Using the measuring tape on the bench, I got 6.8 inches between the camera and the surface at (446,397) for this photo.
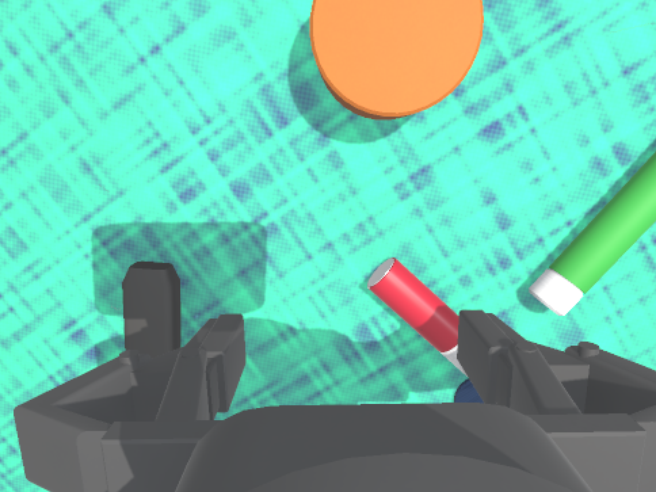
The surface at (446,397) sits 6.8 inches from the camera.
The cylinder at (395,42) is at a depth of 4.5 inches.
